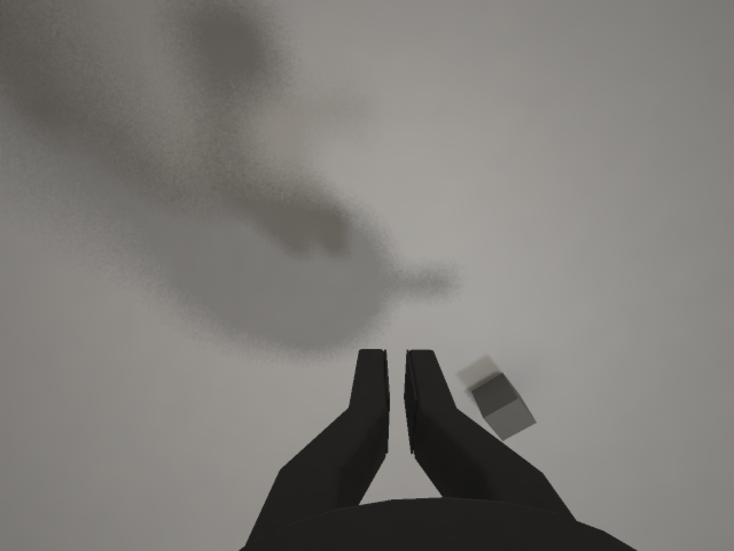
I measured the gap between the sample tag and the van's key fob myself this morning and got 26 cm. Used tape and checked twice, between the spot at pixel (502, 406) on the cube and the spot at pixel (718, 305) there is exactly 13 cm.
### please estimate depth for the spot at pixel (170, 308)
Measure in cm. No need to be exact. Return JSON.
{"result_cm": 19}

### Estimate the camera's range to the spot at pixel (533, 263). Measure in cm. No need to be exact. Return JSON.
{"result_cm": 18}

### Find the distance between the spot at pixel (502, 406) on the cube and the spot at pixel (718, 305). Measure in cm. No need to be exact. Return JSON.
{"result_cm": 13}

